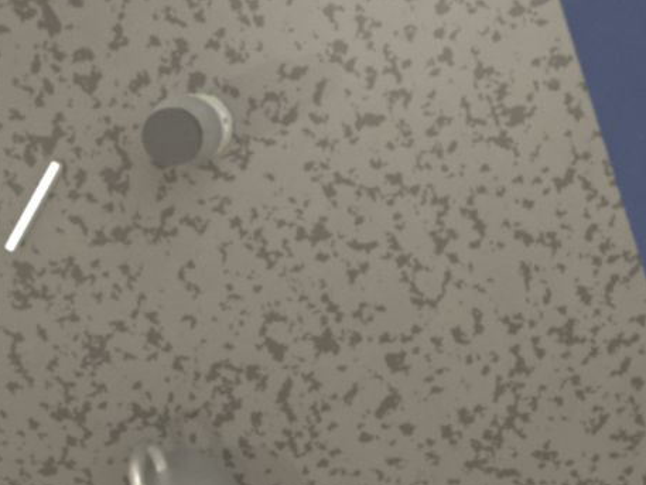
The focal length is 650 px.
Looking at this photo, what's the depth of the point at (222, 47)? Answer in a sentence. Measured from the camera, the point at (222, 47) is 0.448 m away.
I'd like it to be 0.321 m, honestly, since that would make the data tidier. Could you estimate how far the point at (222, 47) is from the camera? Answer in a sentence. The distance between the lens and the point at (222, 47) is 0.448 m.
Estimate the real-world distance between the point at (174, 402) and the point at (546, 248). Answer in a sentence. The 3D distance between the point at (174, 402) and the point at (546, 248) comes to 0.312 m.
